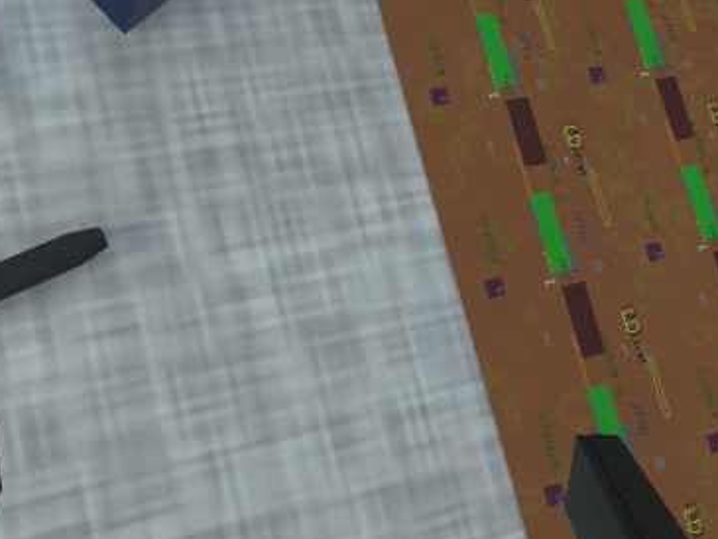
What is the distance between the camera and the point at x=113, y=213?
around 203 millimeters
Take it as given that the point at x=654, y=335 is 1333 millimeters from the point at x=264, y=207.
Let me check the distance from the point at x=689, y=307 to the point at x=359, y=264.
around 1374 millimeters
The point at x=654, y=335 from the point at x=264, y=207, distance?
1333 millimeters
